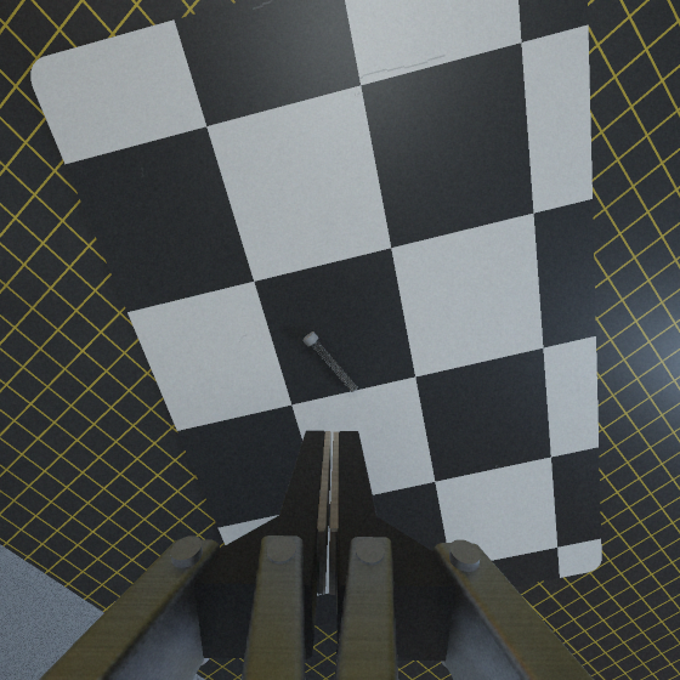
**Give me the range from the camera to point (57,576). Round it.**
Approx. 0.19 m.

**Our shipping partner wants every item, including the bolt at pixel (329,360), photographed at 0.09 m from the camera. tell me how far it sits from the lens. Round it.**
Approx. 0.15 m.

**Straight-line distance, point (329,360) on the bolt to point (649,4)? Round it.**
Approx. 0.18 m.

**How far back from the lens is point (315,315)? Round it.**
Approx. 0.15 m.

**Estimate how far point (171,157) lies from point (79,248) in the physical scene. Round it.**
Approx. 0.06 m.

